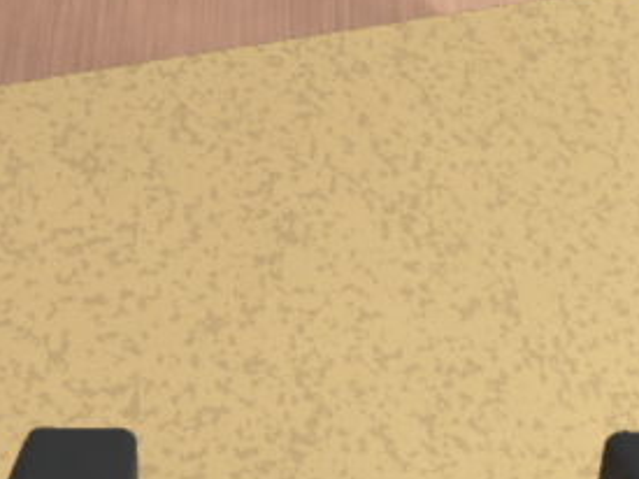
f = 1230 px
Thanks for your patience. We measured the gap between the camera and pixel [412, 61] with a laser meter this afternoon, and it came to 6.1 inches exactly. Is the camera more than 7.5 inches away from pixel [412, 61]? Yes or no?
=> No
